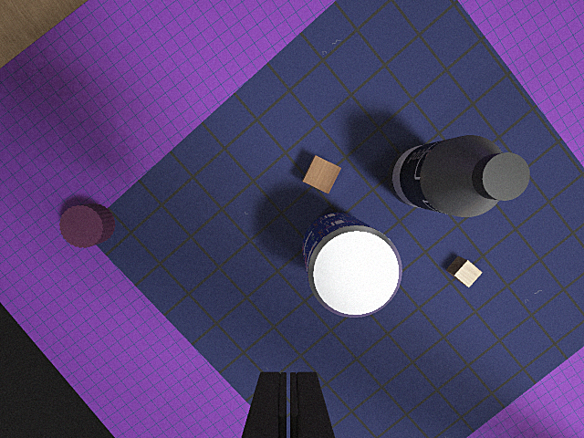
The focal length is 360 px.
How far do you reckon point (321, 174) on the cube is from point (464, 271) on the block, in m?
0.179
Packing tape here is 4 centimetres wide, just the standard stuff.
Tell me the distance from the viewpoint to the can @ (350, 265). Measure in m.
0.274
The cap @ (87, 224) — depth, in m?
0.352
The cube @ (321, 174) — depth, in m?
0.347
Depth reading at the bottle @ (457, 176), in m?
0.248
